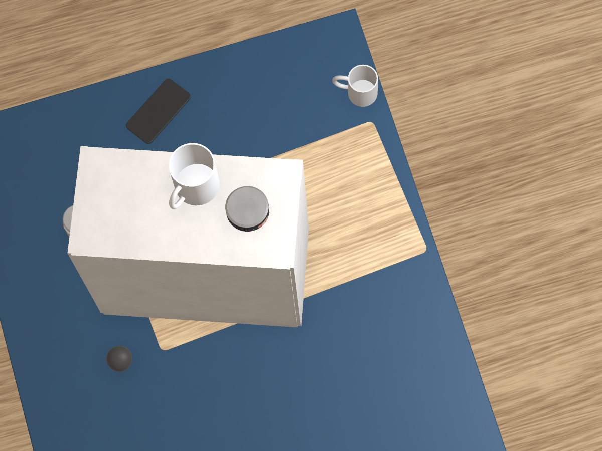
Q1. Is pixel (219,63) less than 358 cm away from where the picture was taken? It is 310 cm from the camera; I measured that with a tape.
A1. Yes

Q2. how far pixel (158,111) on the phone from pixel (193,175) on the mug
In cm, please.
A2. ~45 cm

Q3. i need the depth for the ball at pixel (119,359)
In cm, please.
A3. ~289 cm

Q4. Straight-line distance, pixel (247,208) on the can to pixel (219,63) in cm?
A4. ~57 cm

